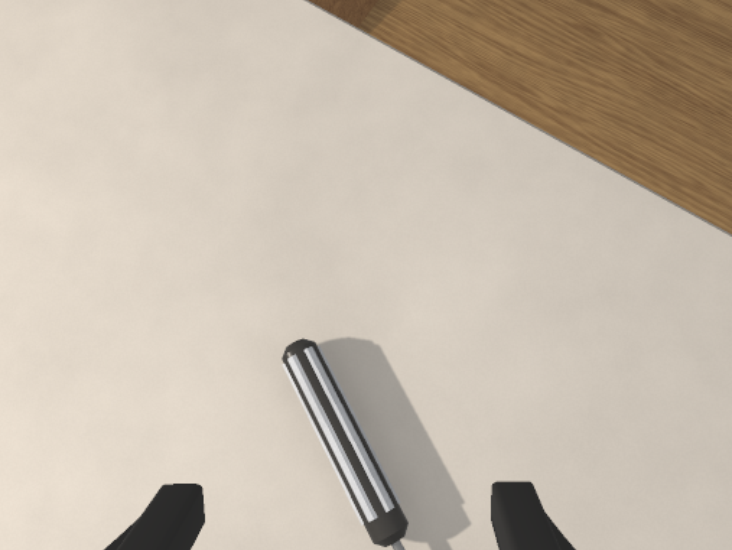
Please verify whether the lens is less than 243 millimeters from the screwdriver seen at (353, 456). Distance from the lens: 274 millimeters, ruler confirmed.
No.
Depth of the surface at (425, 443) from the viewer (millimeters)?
290
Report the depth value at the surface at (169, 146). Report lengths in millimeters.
345
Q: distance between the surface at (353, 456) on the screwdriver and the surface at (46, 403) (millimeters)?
159
